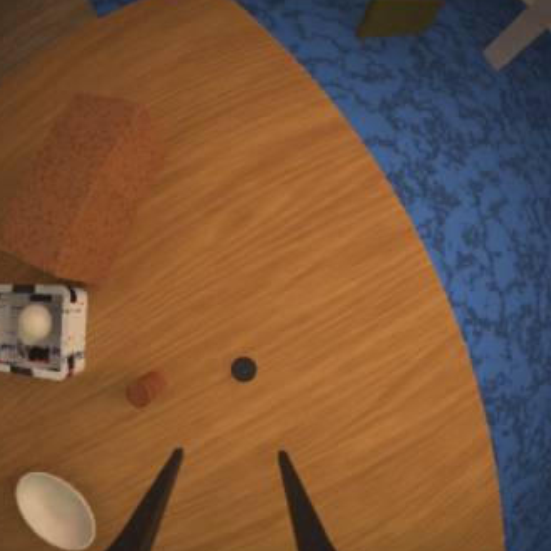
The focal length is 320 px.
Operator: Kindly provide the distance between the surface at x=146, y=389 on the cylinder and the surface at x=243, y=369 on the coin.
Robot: 3.5in
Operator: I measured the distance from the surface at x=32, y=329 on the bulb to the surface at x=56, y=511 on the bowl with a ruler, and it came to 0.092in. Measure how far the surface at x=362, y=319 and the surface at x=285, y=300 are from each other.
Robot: 2.9in
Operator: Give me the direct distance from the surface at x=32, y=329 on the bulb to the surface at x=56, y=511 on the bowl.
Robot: I think there's been a mix-up: it looks like 8.6in, not 0.092in.
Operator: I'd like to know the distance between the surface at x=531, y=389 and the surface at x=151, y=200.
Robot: 77.6in
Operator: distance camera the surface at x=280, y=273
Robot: 11.3in
